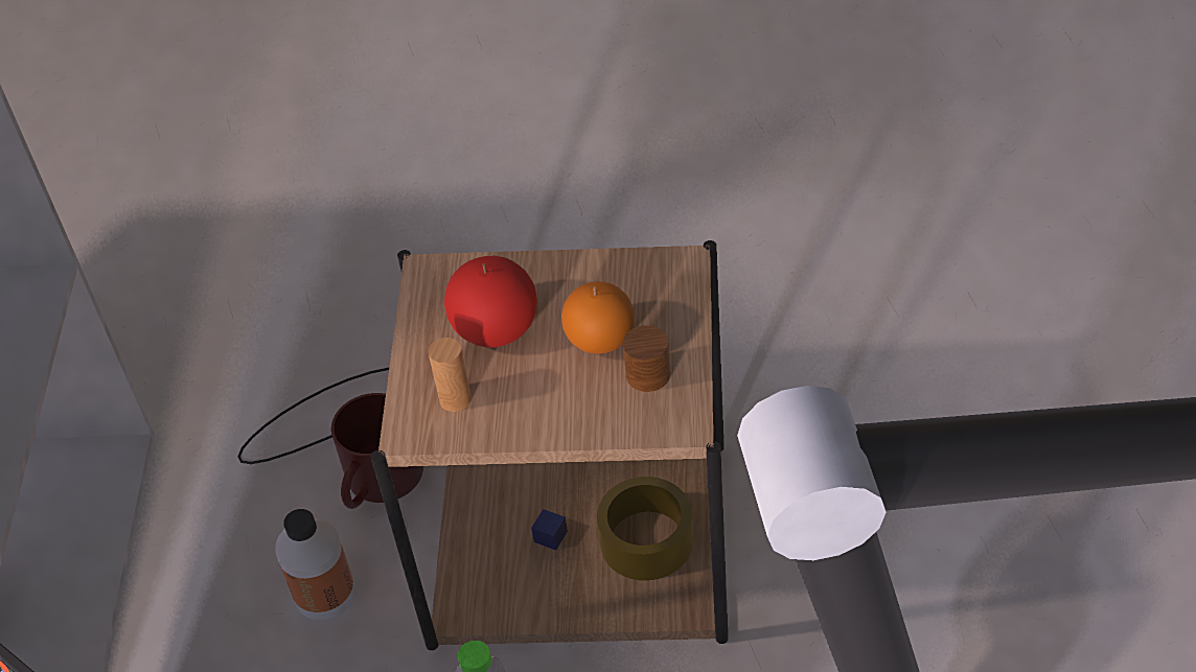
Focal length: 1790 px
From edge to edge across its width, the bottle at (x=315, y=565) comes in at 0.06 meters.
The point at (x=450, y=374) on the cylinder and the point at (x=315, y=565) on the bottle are 0.31 meters apart.
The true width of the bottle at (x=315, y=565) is 0.06 meters.
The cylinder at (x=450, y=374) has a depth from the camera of 1.51 meters.
